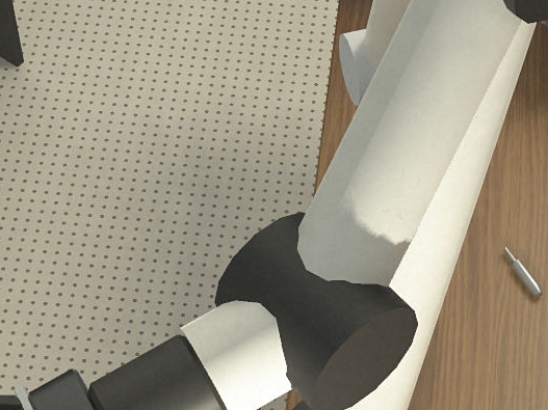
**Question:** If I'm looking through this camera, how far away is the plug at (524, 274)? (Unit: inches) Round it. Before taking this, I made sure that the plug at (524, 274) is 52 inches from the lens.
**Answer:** 52

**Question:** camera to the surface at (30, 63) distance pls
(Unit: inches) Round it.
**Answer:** 93

